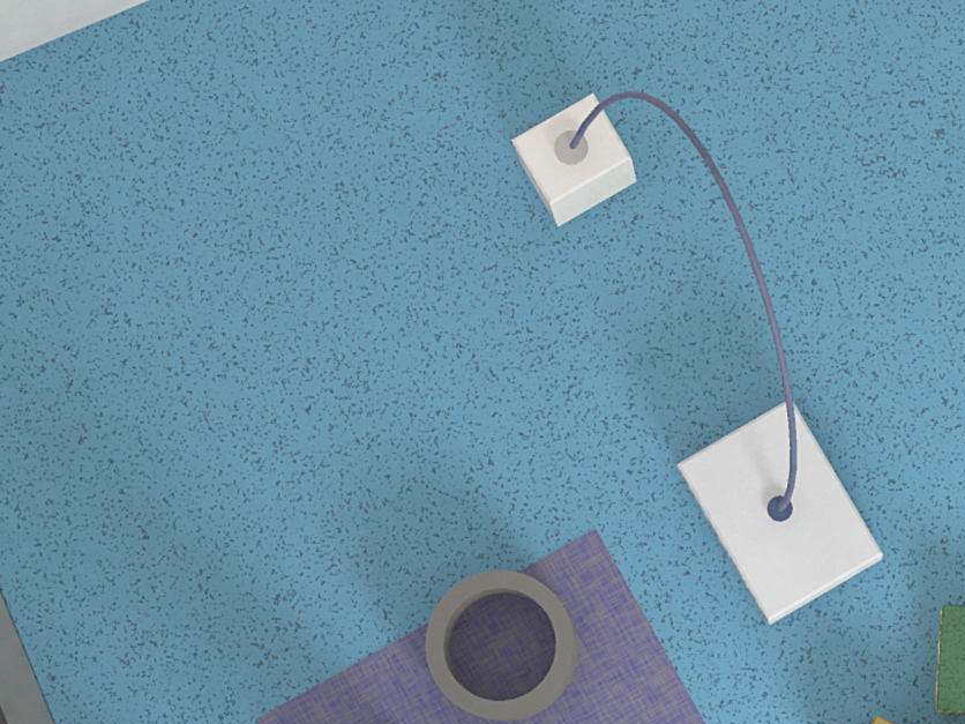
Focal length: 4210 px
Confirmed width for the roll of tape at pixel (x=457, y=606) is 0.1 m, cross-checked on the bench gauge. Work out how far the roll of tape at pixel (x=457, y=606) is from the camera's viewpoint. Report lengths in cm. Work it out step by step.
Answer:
Physical span = 10.0 cm (as stated)
Edges: (447, 592), (554, 699)
Apparent span = √((554 - 447)² + (699 - 592)²) = 151 px
Depth = focal length · physical span / apparent span = 4210 · 10.0 / 151 = 278.8 cm
